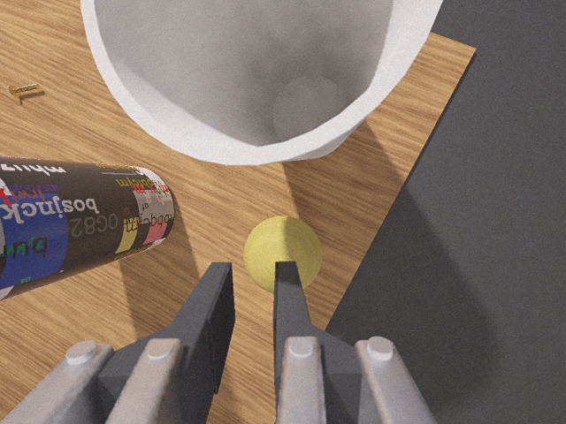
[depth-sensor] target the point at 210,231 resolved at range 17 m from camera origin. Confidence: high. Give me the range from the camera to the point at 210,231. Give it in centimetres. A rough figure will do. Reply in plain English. It looks closer to 17 cm, so I'd double-check that 17 m.
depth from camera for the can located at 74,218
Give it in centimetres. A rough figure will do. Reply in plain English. Looks like 11 cm.
